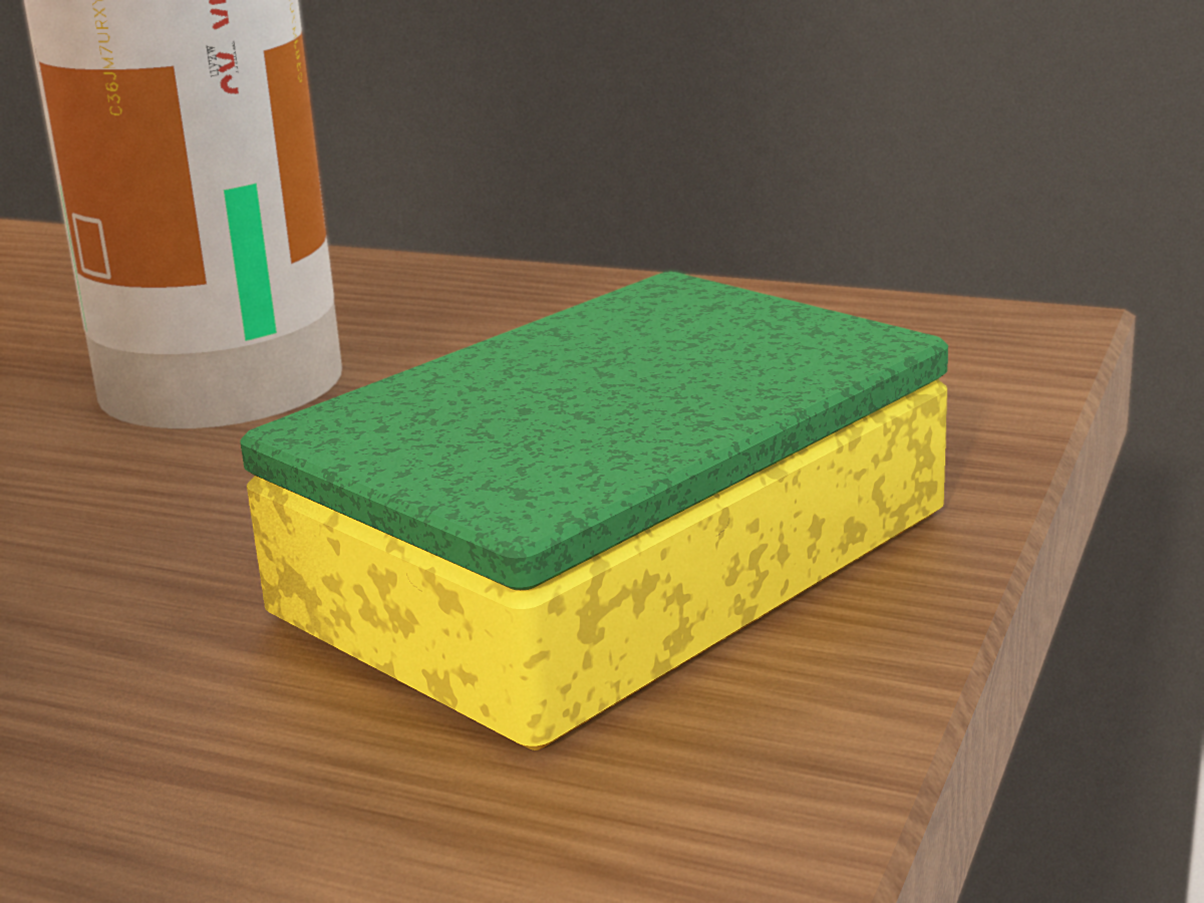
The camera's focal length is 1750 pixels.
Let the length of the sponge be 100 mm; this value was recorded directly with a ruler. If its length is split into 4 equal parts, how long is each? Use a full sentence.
It works out to 25 mm.
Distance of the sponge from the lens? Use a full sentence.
The camera sees the sponge at a depth of 216 mm.
